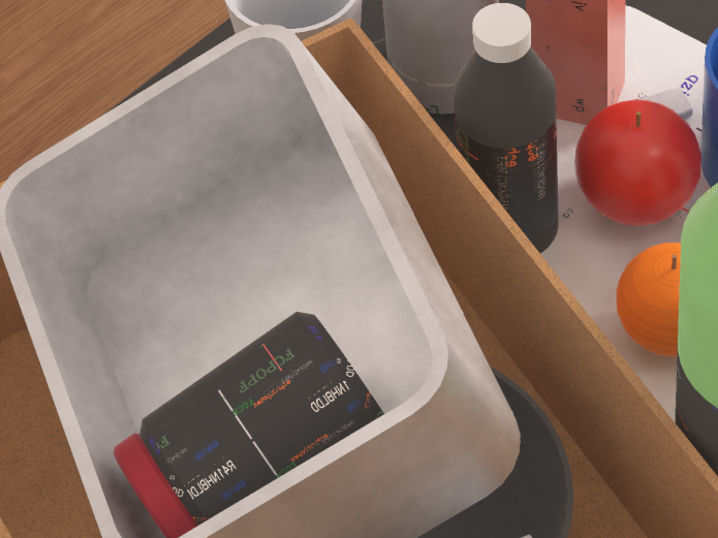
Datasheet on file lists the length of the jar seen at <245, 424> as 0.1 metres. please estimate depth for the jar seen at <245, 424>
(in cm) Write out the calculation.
True size ≈ 10.0 cm (given)
Edge pixels: (138, 497), (346, 358)
Size in the image = √((346 - 138)² + (497 - 358)²) = 250 px
Focal length ≈ 2770 px
Distance = focal length × true size / size in the image = 2770 × 10.0 / 250 = 110.8 cm
